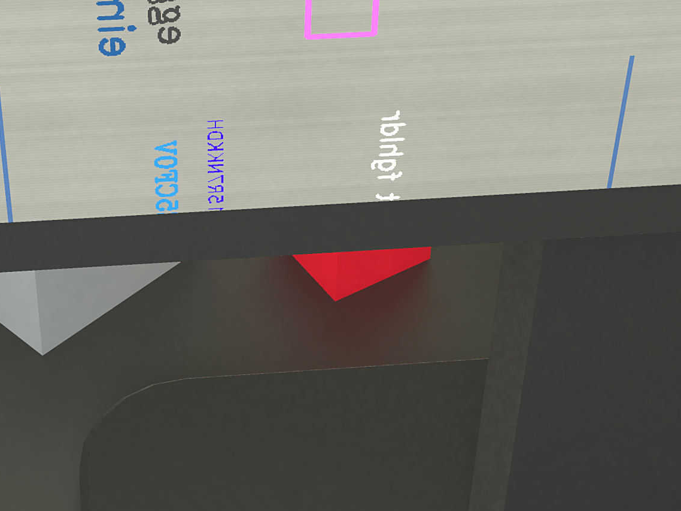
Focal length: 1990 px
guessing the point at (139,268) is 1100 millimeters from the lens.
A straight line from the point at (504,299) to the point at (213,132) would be 94 millimeters long.
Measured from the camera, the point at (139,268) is 494 millimeters away.
